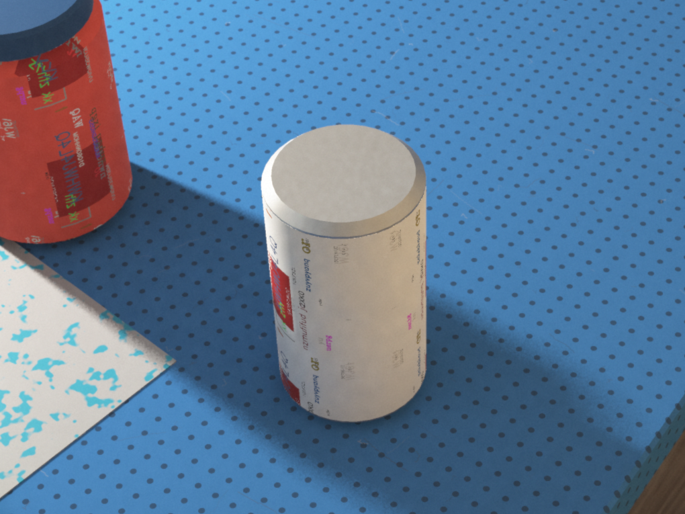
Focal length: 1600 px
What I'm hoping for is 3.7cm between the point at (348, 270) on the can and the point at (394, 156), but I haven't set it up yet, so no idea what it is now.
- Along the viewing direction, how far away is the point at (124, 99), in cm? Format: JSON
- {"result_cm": 86.6}
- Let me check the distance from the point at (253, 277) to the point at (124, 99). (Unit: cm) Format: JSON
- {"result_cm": 15.6}
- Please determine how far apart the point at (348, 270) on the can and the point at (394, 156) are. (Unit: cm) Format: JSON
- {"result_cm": 5.1}
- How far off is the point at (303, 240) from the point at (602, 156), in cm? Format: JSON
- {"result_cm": 25}
